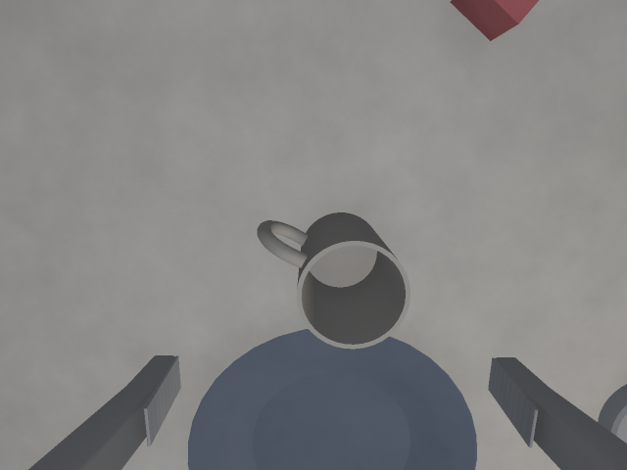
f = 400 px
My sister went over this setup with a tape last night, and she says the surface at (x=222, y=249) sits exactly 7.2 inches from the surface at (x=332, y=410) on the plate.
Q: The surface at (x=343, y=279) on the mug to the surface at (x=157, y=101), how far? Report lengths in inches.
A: 8.4 inches
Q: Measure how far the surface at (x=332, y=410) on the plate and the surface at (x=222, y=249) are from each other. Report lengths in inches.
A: 7.2 inches
